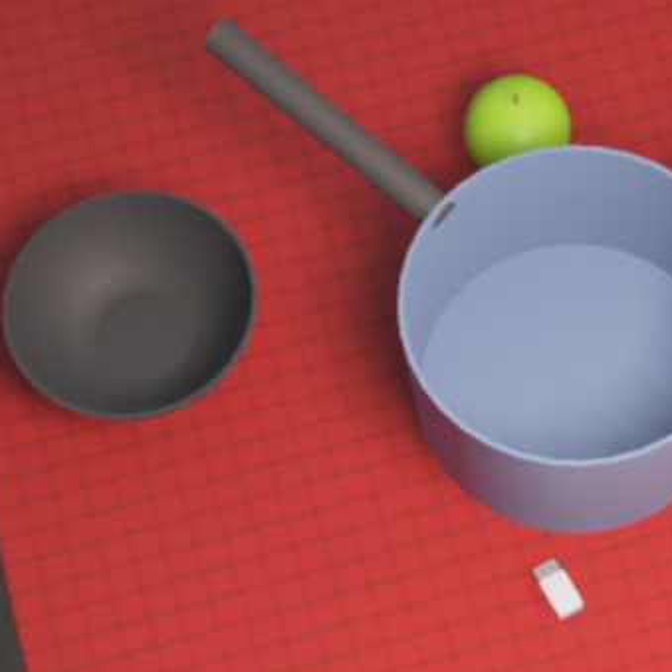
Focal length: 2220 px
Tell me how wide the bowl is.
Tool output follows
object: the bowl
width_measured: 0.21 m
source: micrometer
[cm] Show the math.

Actual size: about 21.0 cm, as given
There's nothing to calculate: the width is 21.0 cm.
